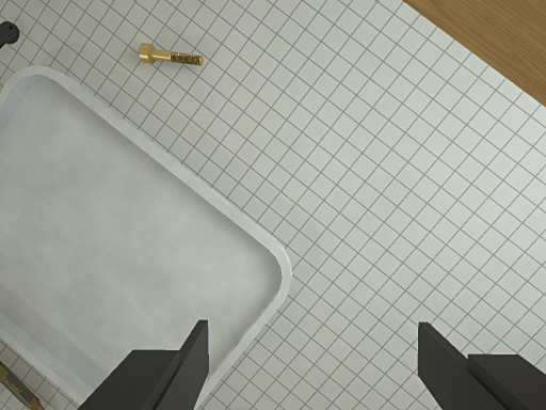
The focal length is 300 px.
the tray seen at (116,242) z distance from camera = 27.1 centimeters
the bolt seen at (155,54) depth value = 24.9 centimeters
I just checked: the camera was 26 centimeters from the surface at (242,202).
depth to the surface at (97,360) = 27.9 centimeters
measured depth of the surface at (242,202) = 26 centimeters
